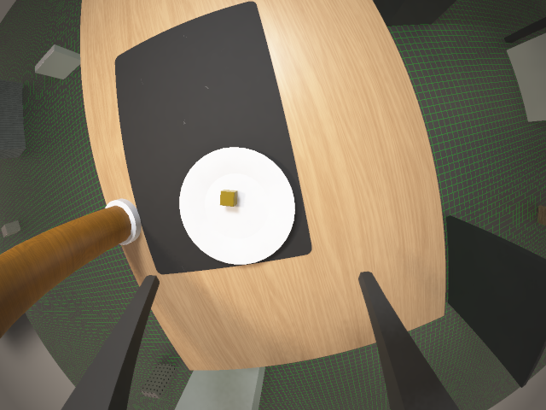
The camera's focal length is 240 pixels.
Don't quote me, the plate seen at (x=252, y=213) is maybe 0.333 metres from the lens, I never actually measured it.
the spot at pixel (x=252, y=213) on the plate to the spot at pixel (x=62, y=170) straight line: 2.086 metres.
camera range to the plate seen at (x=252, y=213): 0.38 metres.
